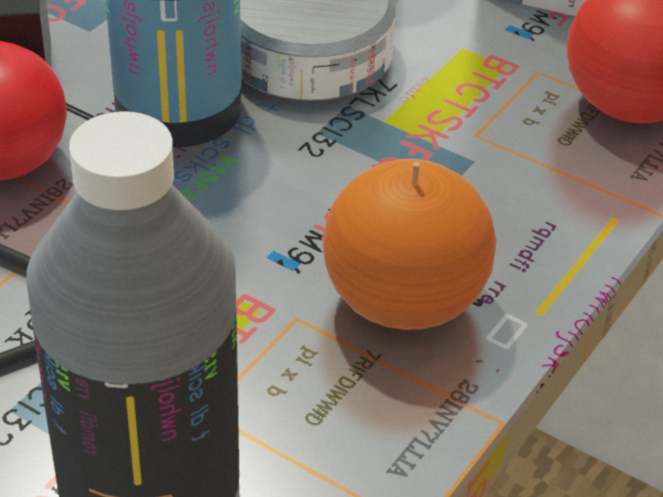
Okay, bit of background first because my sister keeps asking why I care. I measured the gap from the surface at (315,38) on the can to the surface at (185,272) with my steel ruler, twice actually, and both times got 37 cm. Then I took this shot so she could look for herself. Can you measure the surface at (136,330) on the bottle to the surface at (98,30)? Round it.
46 cm
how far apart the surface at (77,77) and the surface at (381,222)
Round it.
30 cm
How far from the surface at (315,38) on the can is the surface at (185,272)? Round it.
37 cm
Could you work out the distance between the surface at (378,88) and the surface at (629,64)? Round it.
17 cm
